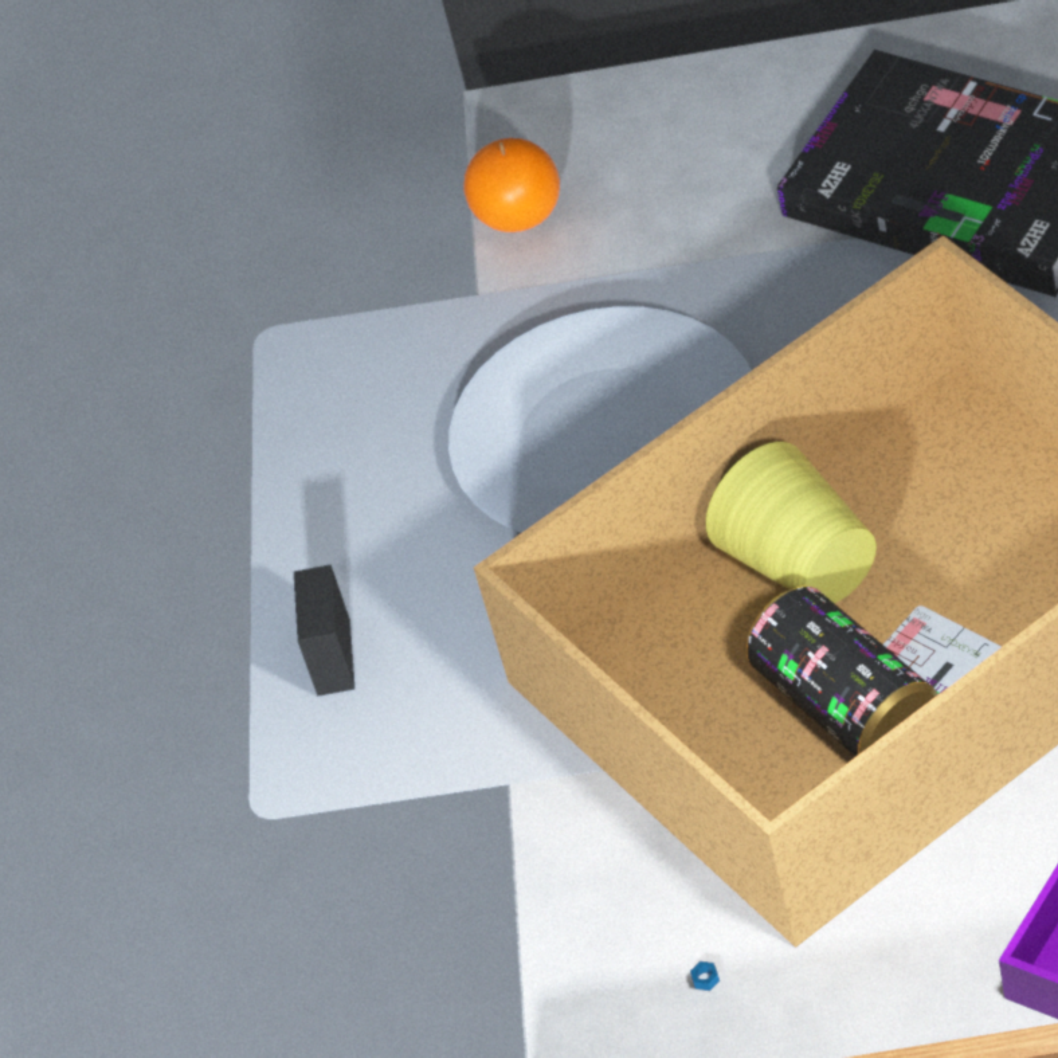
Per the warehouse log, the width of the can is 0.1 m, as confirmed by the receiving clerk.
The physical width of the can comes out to 0.1 m.
